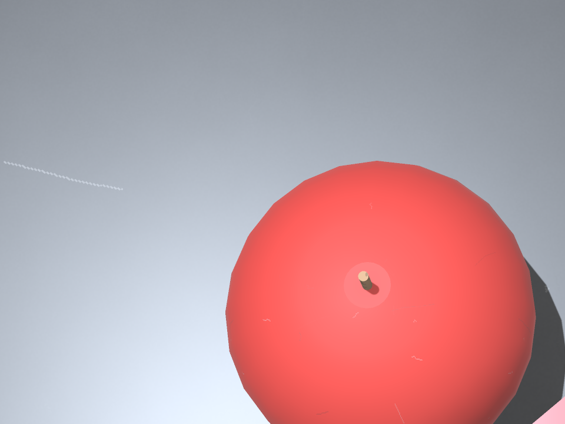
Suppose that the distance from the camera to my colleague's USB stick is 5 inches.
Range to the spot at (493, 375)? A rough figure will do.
about 22 inches

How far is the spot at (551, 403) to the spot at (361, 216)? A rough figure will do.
about 4 inches

